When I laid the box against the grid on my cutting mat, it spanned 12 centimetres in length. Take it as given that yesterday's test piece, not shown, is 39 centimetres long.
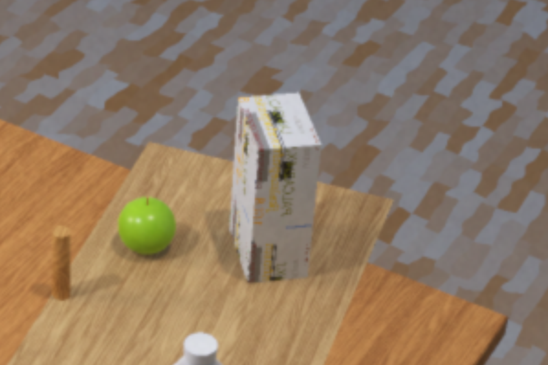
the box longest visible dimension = 12 centimetres
